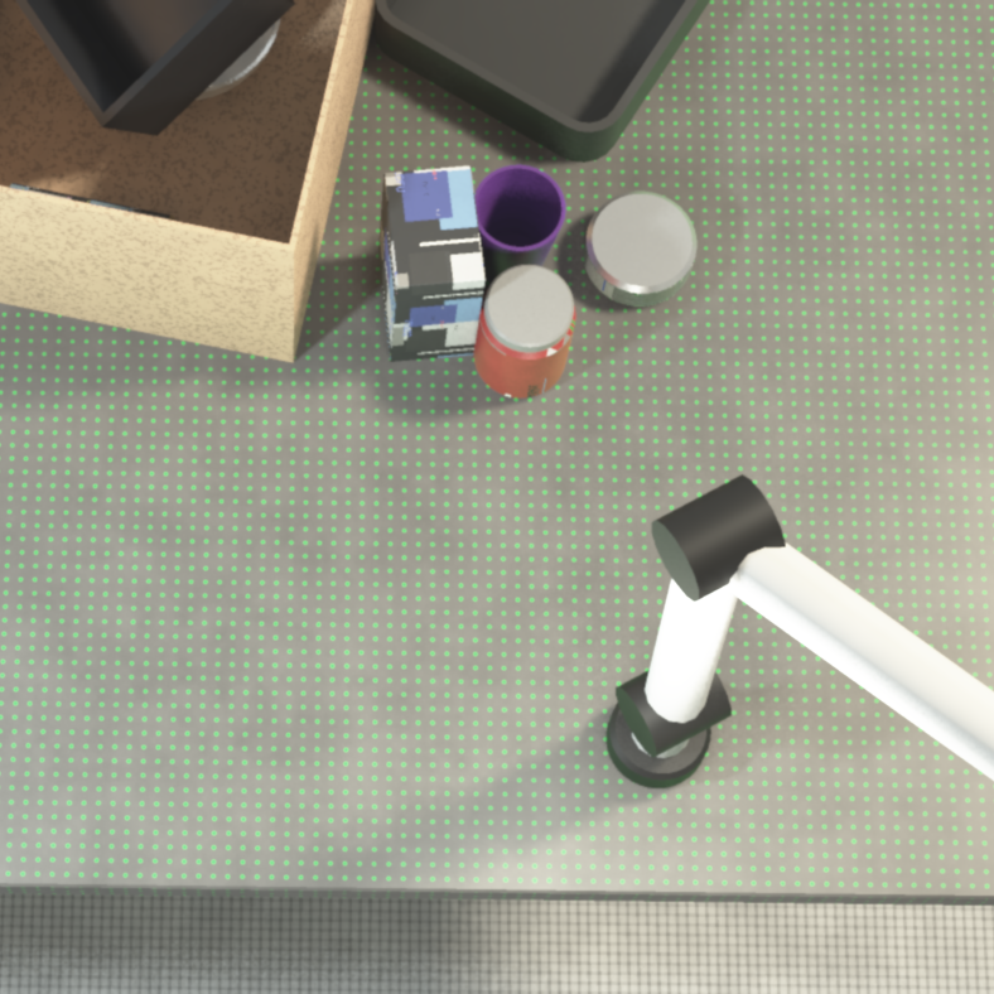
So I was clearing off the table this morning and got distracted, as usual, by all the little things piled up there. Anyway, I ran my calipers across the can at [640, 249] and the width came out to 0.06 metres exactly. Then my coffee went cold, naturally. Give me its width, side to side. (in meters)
0.06
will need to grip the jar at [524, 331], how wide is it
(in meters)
0.05
